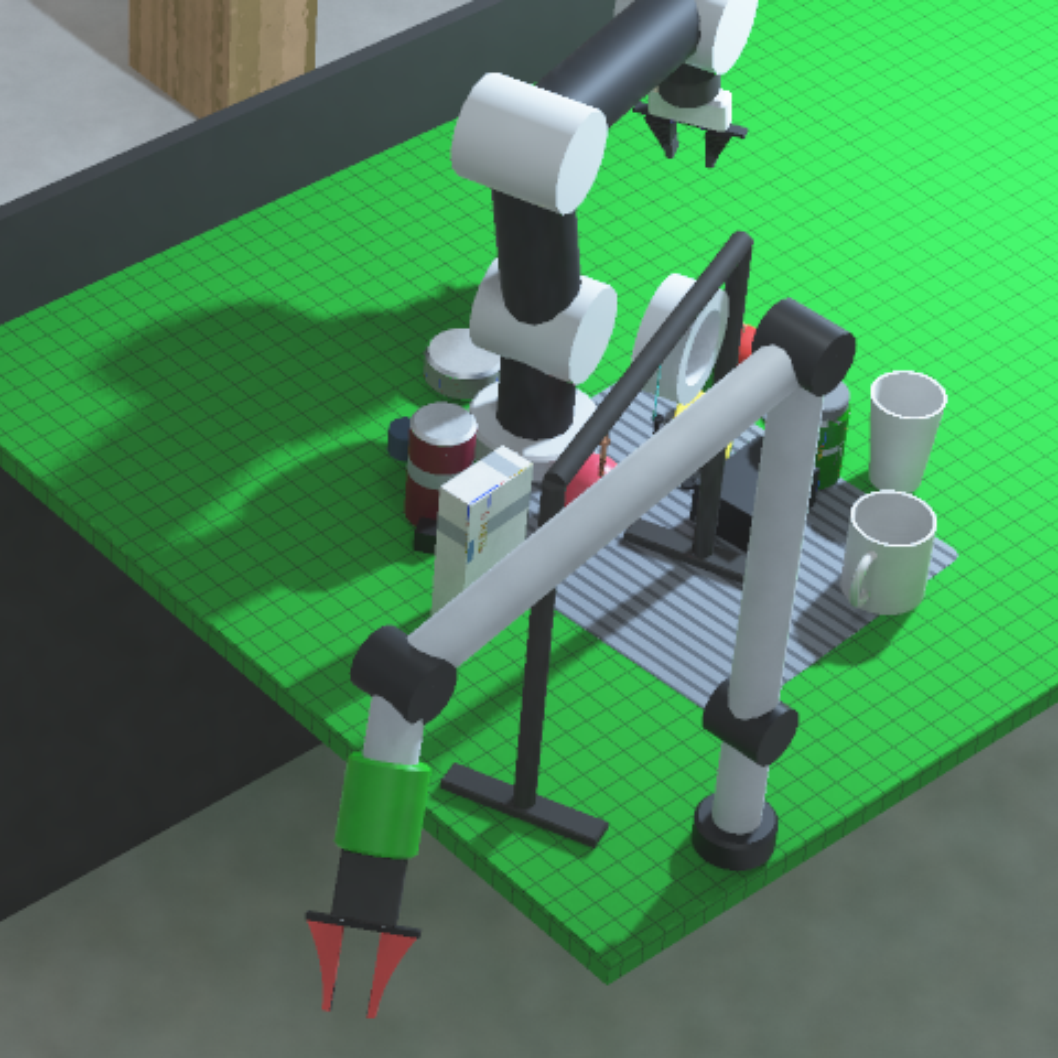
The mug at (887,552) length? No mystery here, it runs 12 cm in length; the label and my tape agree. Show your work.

Physical span = 12.0 cm (your figure)
No estimate is needed, so the answer is 12.0 cm.
